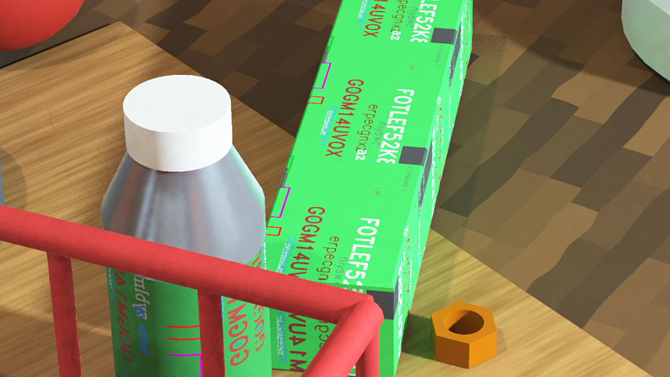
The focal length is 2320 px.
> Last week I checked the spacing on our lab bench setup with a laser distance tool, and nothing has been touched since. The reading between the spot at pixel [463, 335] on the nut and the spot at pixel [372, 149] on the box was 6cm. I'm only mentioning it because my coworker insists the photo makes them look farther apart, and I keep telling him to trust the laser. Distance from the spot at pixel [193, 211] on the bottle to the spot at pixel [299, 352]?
It comes to 7cm.
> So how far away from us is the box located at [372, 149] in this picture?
Depth: 61cm.
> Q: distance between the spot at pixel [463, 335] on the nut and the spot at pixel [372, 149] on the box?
The stated value is 6cm.
